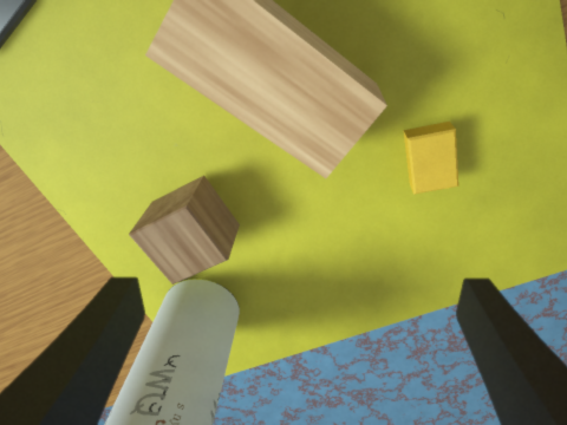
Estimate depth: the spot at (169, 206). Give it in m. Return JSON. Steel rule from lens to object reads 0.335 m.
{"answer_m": 0.335}

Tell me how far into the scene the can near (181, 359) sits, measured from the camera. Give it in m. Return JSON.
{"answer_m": 0.327}

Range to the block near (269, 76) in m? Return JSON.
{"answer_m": 0.258}

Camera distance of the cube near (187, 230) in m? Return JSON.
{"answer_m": 0.323}

